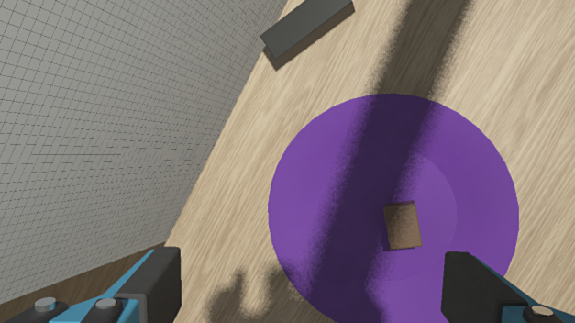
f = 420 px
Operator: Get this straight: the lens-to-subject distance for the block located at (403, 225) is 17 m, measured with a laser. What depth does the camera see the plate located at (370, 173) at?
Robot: around 18.4 inches
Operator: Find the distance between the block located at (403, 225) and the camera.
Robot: Roughly 16.7 inches. The 17 m figure must have the wrong number or unit.
